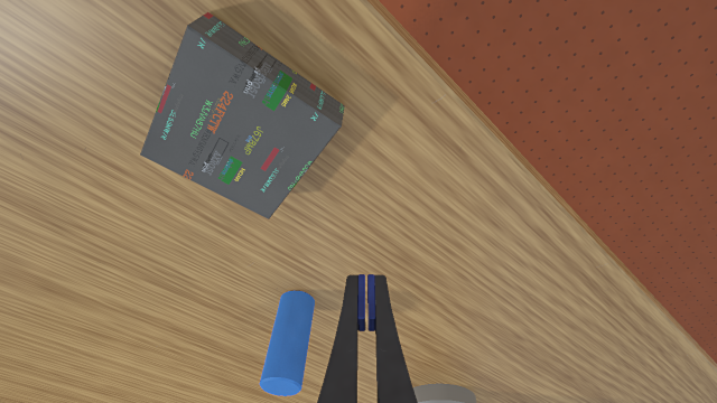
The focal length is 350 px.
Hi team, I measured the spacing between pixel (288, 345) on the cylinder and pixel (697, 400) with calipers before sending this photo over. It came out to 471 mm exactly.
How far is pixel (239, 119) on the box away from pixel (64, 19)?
approx. 91 mm
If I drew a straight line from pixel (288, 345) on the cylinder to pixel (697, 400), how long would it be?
471 mm
